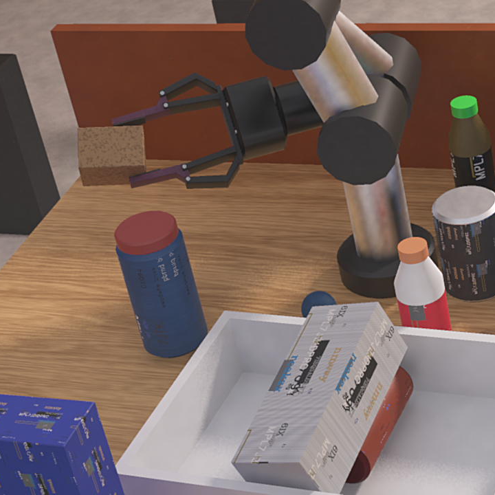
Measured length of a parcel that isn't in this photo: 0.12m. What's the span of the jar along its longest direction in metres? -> 0.16m
